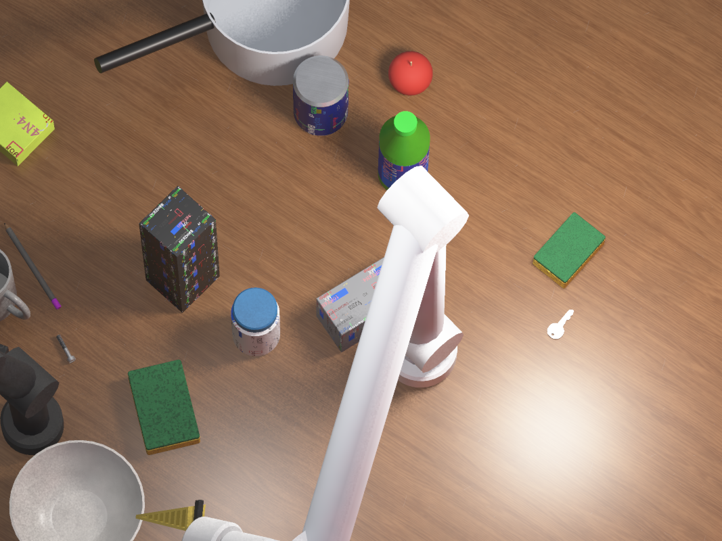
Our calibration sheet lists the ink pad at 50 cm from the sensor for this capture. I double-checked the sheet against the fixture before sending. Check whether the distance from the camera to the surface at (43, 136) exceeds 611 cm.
no
